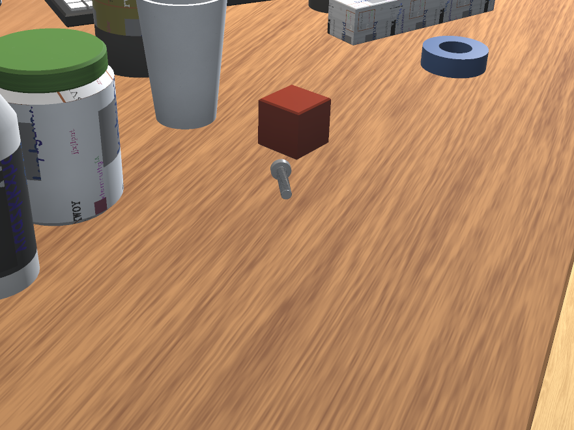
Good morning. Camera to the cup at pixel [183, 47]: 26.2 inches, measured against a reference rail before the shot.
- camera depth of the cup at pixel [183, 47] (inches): 26.2
